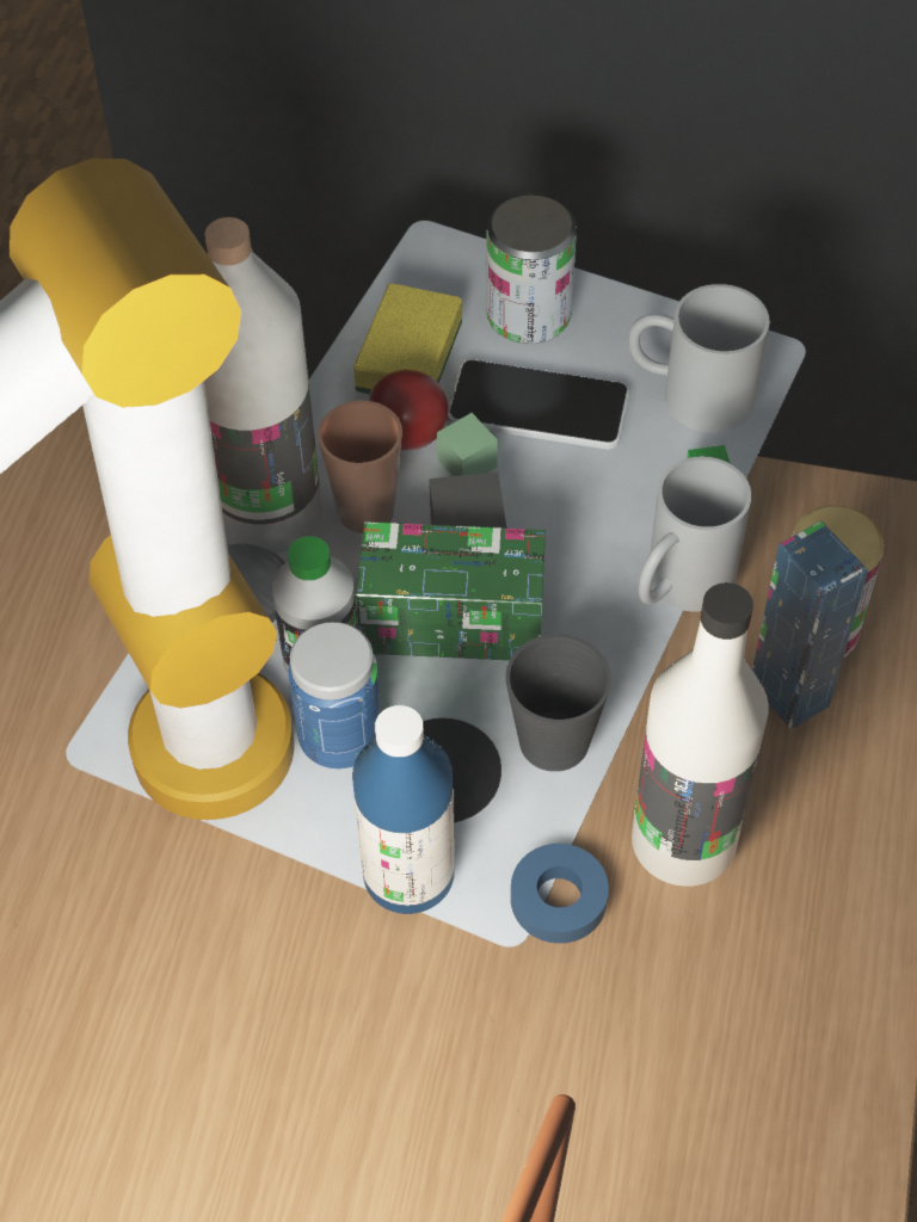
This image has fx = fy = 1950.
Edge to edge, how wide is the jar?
About 0.06 m.
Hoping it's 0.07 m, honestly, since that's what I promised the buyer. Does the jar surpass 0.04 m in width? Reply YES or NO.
YES.
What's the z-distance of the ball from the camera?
About 1.56 m.
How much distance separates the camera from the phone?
About 1.63 m.
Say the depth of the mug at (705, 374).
About 1.56 m.
